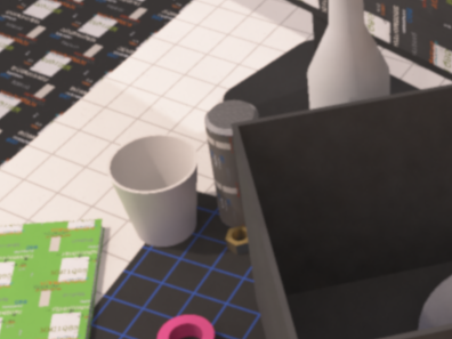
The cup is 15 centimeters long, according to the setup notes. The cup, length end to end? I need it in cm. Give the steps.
True size ~ 15.0 cm (your figure)
There's nothing to calculate: the length is 15.0 cm.
